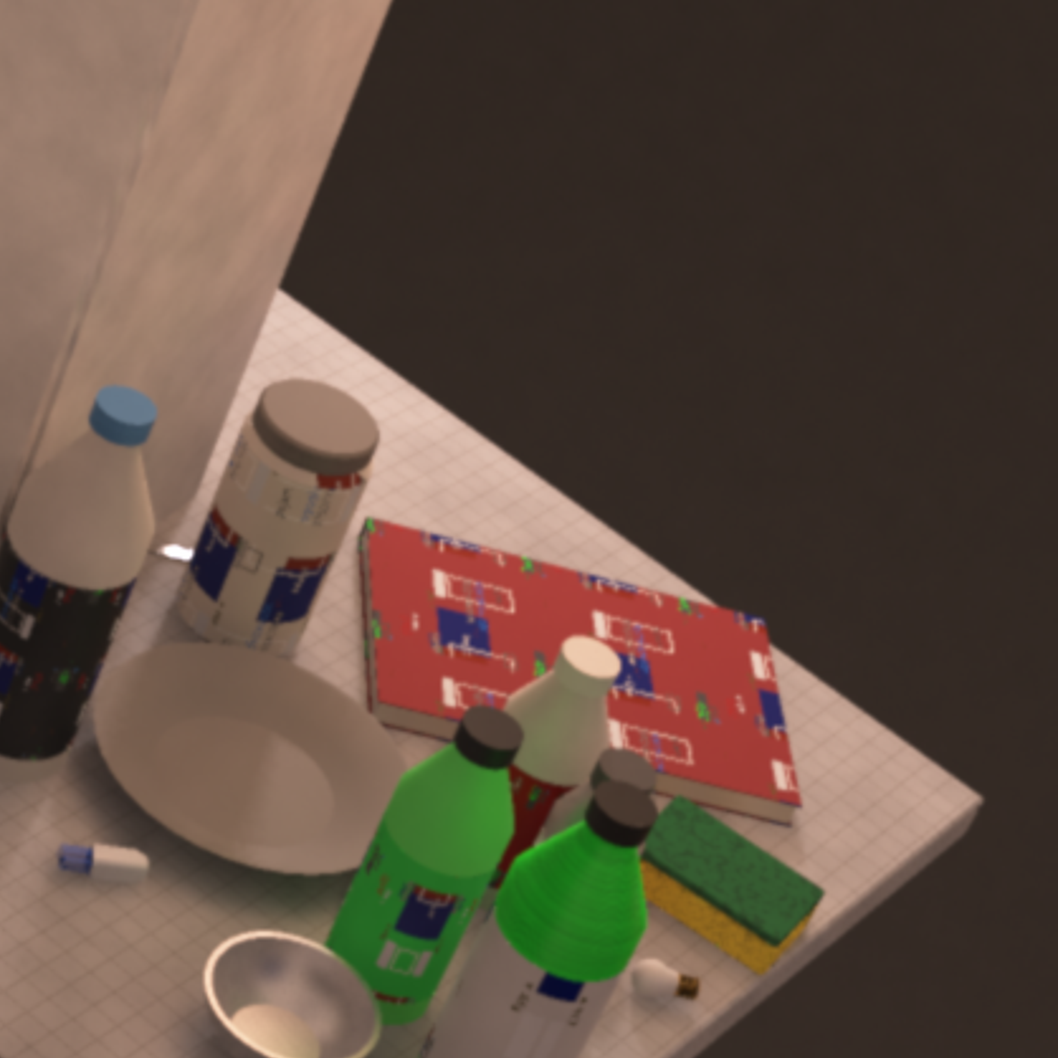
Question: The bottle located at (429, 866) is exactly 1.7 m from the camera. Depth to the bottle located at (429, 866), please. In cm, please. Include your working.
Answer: Depth ≈ 170.0 cm (from the question)
Answer: 170.0 cm
